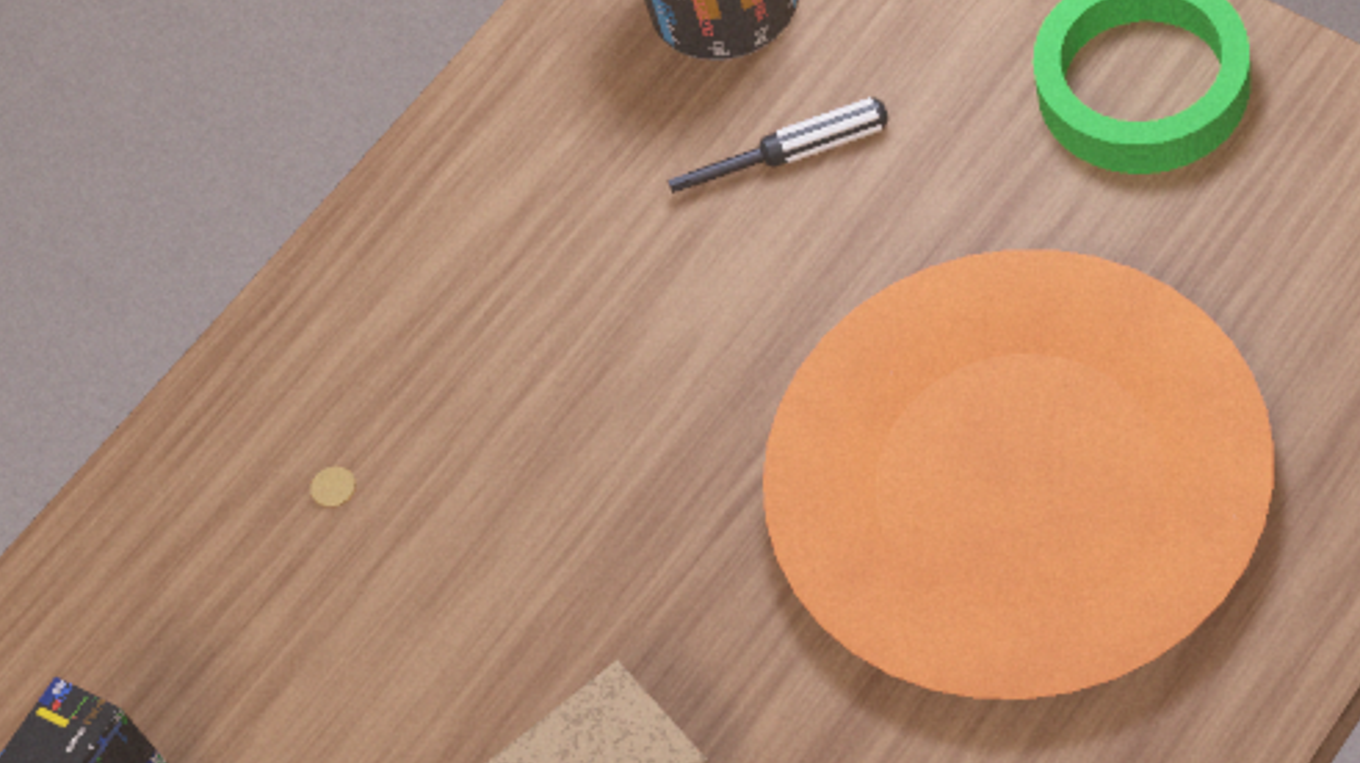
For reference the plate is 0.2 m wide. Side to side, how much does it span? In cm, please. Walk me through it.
Real span = 20.0 cm, as given
Answer: 20.0 cm
